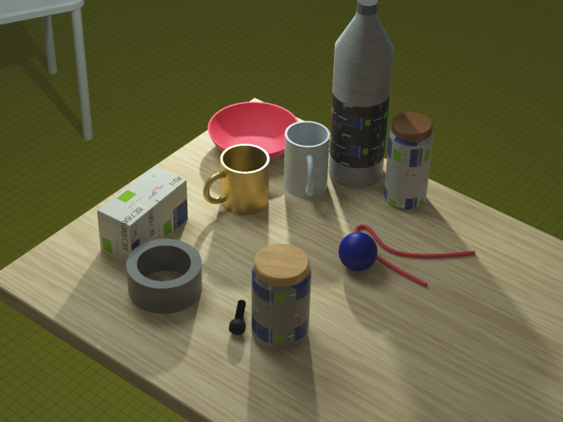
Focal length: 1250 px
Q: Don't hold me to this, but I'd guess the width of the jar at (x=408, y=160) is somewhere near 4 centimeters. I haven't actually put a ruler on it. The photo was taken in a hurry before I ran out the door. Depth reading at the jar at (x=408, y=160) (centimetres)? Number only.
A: 187
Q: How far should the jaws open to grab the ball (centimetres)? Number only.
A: 6
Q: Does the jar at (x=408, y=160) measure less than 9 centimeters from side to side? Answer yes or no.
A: yes
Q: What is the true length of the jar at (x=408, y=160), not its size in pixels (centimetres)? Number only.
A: 15
